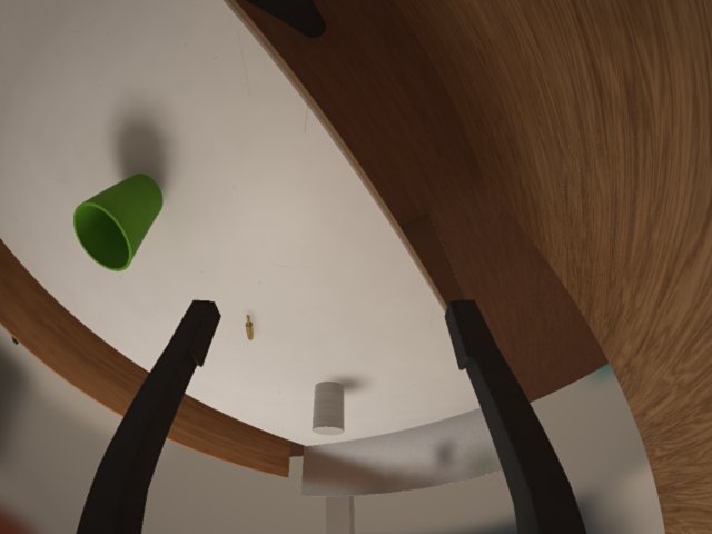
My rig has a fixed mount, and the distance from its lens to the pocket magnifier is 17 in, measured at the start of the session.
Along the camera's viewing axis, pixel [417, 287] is 12.6 in out.
